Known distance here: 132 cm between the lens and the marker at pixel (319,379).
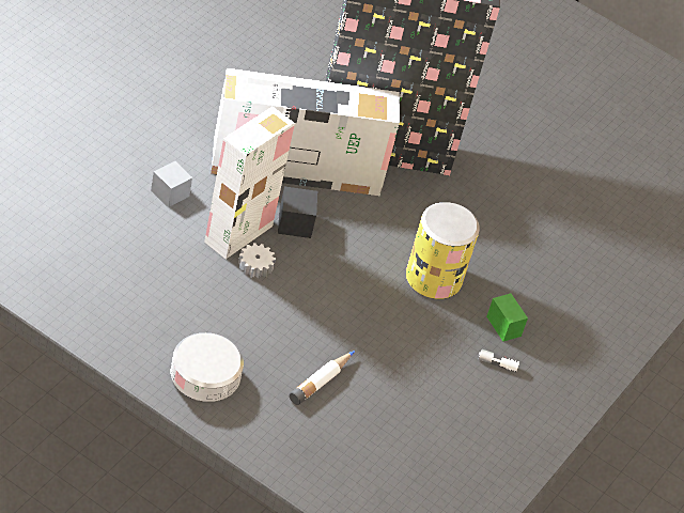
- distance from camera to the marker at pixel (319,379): 132 cm
